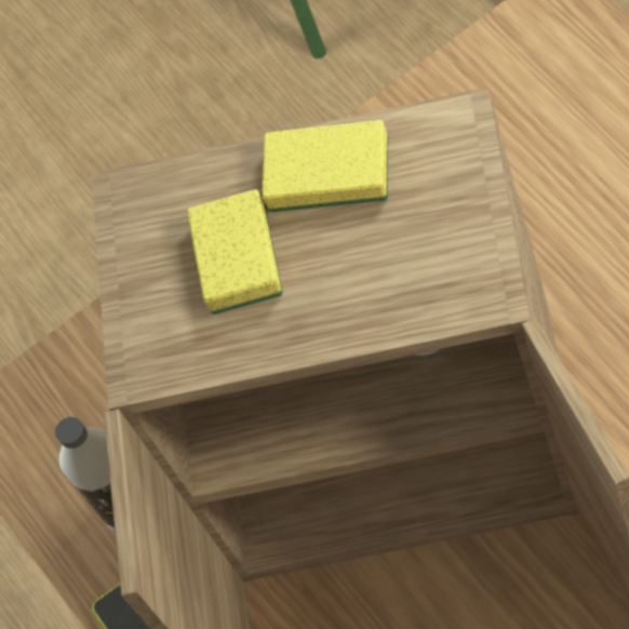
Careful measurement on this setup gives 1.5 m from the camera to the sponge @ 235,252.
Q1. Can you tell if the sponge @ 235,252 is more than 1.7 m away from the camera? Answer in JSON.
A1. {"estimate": false}

